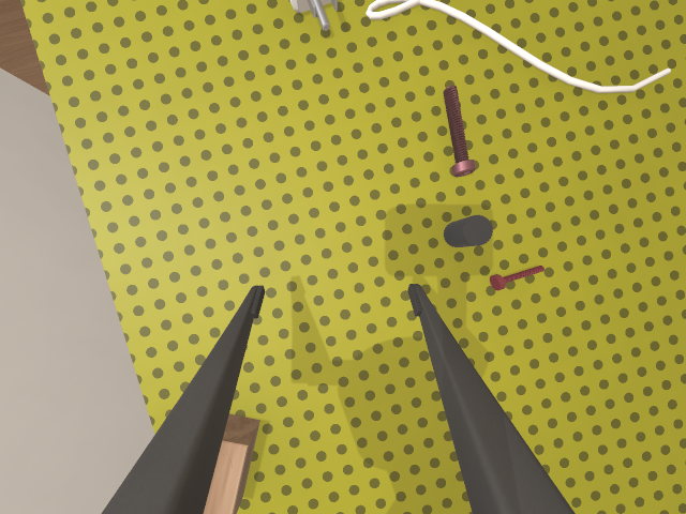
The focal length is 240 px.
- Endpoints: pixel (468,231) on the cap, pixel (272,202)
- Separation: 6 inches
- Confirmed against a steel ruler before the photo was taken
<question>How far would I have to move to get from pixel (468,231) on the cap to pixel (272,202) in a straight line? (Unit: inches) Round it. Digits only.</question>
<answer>6</answer>
